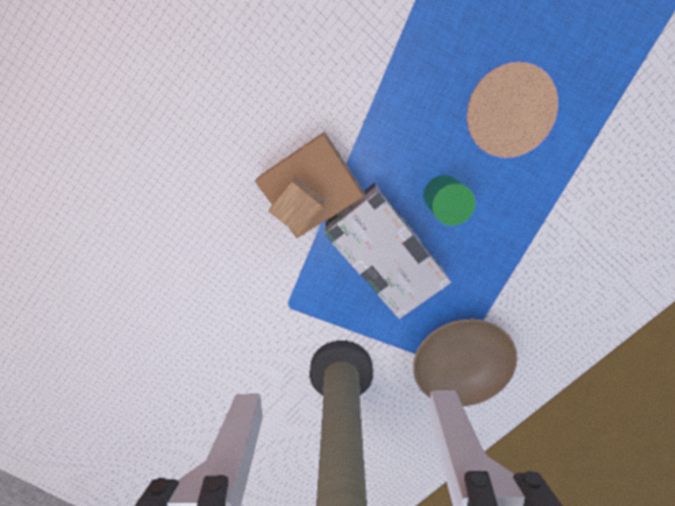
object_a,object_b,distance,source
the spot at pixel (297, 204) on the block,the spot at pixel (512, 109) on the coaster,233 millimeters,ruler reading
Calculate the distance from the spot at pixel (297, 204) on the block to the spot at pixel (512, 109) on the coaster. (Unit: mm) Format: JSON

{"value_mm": 233}

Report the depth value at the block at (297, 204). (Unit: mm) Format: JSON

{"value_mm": 358}

